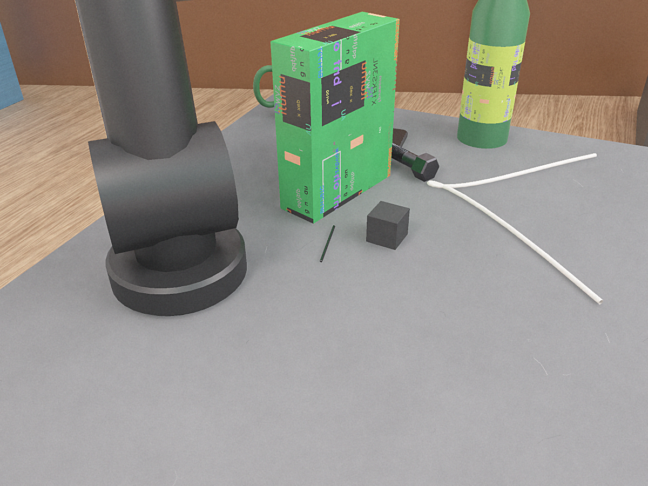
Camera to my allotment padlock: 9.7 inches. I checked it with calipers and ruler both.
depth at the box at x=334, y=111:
26.7 inches
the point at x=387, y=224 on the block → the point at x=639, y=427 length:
12.2 inches
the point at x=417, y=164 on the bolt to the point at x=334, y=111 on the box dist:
6.9 inches
